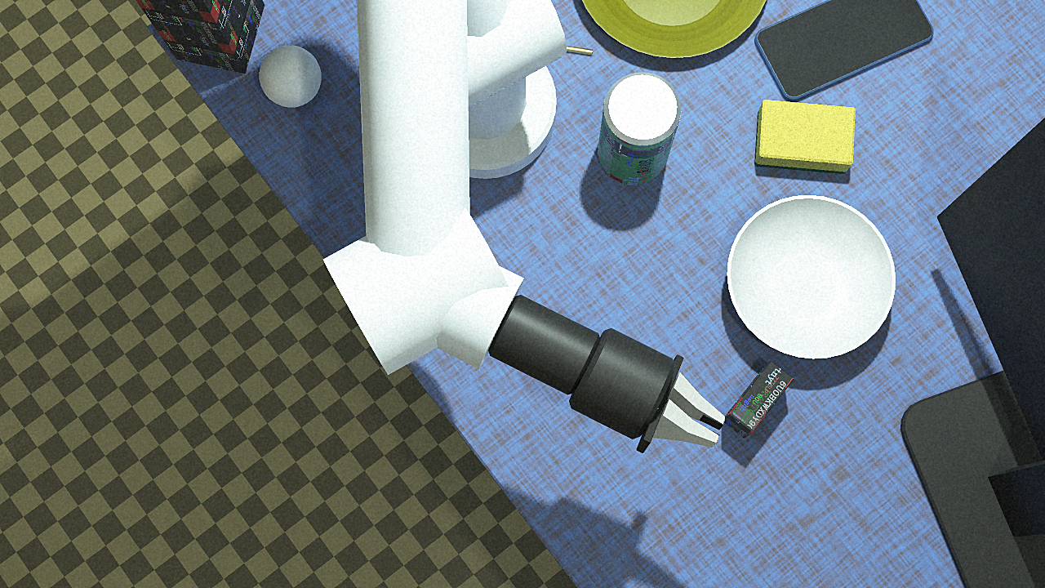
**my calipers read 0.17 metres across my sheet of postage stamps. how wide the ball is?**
Roughly 0.06 metres

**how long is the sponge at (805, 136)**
Roughly 0.09 metres

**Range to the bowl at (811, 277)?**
Roughly 1.21 metres

